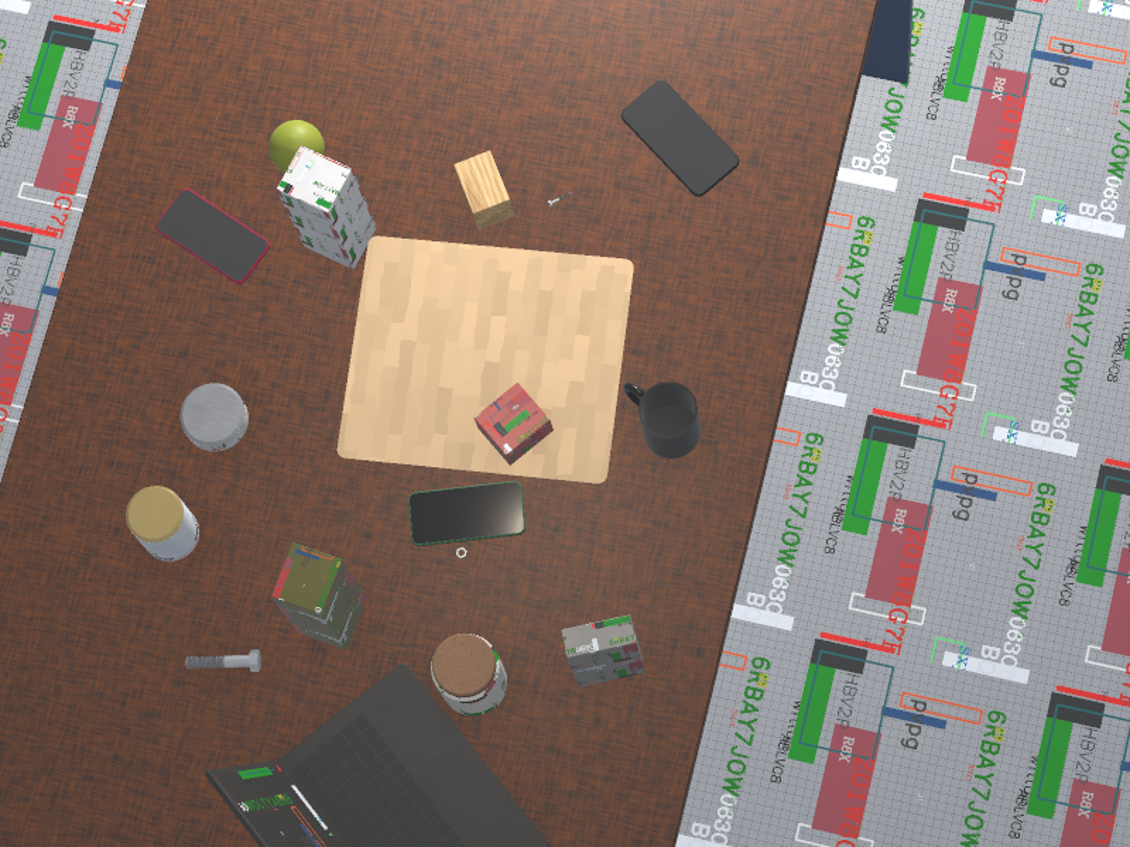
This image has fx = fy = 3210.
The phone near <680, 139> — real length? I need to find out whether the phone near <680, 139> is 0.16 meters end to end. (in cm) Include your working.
Depth ≈ 424.1 cm
Endpoints: (639, 95), (719, 179)
Span in pixels = √((719 − 639)² + (179 − 95)²) = 116 px
Physical span = depth × span in pixels / focal length = 424.1 × 116 / 3210 = 15.3 cm
